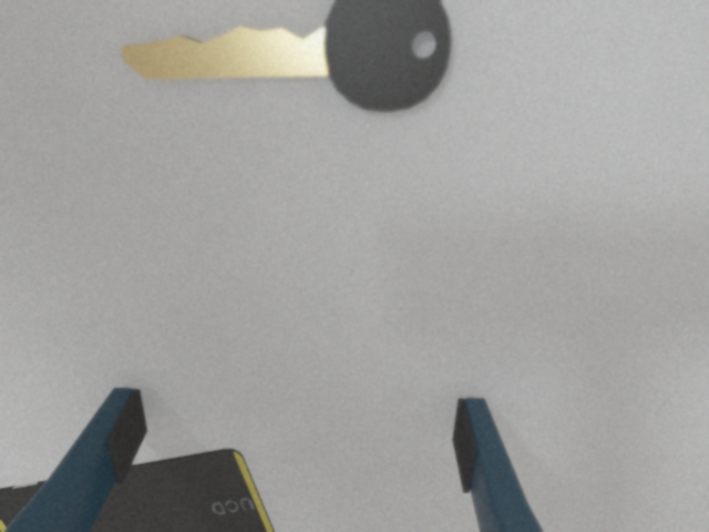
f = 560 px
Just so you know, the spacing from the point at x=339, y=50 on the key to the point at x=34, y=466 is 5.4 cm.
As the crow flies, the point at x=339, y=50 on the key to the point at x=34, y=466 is 5.4 cm.
